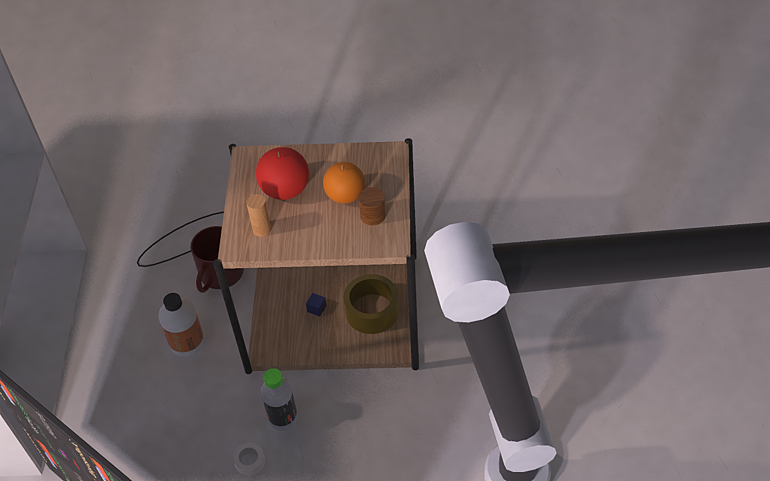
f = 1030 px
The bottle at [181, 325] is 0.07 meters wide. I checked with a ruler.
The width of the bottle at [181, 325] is 0.07 meters.
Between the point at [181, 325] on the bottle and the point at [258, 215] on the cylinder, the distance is 0.37 meters.
